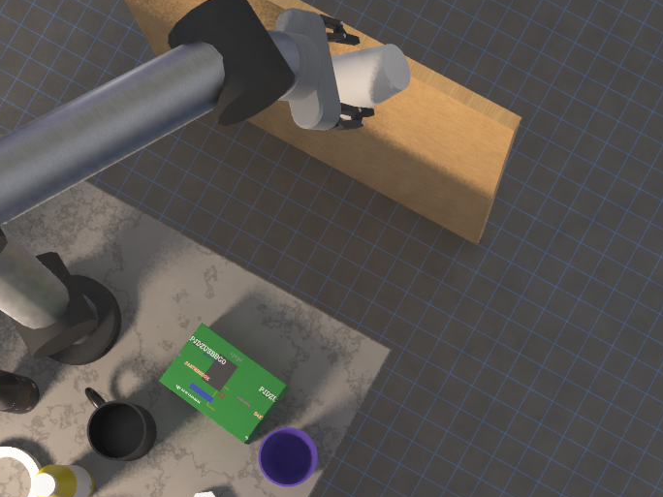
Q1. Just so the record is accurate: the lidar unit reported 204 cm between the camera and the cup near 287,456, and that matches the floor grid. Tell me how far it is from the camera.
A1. The depth is 204 cm.

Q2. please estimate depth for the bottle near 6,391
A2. The depth is 192 cm.

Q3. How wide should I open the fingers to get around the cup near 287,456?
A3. 9 cm

